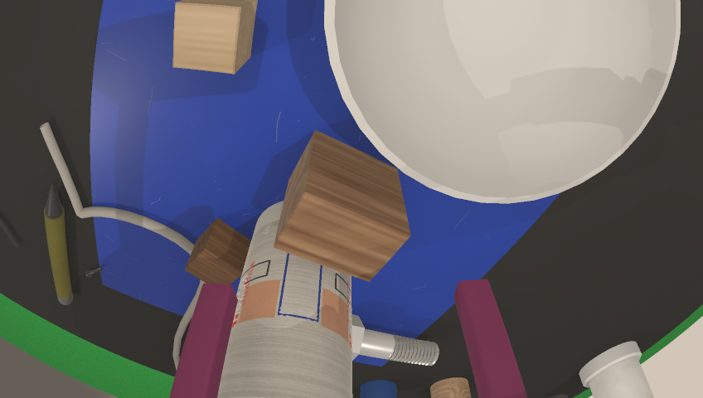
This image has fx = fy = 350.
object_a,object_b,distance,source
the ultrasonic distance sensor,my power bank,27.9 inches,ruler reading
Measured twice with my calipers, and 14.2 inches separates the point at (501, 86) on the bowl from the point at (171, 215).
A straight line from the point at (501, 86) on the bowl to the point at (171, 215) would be 14.2 inches long.
